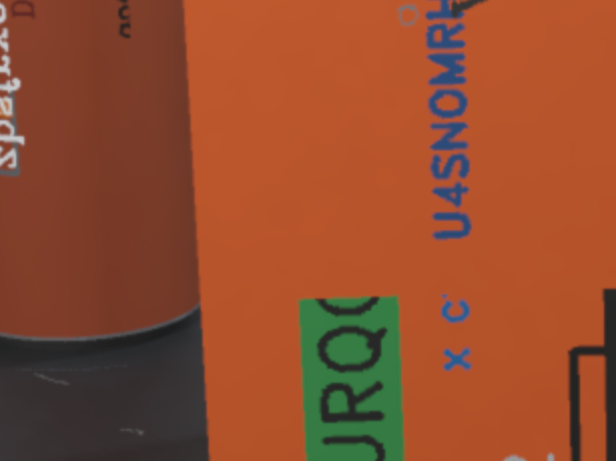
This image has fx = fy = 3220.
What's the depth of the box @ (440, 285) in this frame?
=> Relative to the camera, the box @ (440, 285) sits at a depth of 58.7 centimetres.
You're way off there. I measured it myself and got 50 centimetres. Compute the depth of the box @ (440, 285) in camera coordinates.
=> The camera is separated from the box @ (440, 285) by 50 centimetres.
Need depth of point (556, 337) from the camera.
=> Seen from the camera, point (556, 337) lies at a depth of 50.2 centimetres.
